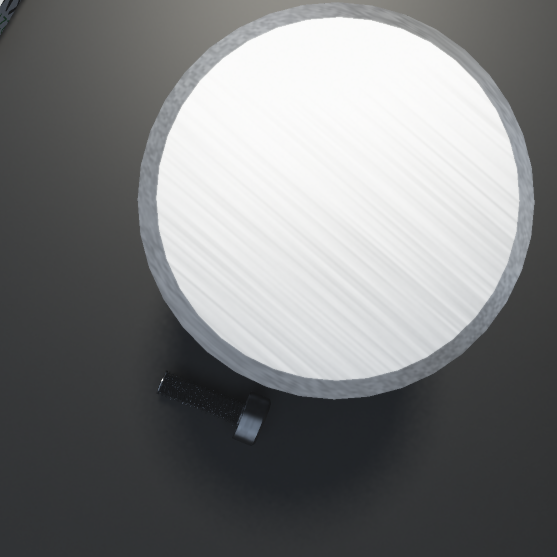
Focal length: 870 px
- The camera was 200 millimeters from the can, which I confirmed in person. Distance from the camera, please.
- 200 millimeters
